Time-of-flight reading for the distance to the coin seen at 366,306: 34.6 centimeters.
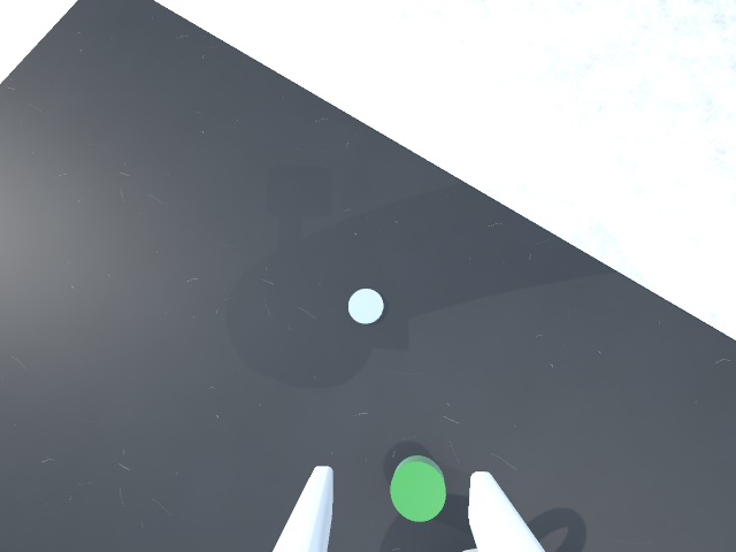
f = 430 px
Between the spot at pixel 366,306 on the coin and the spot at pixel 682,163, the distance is 133.3 centimeters.
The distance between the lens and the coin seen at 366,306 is 34.6 centimeters.
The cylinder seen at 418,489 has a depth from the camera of 28.7 centimeters.
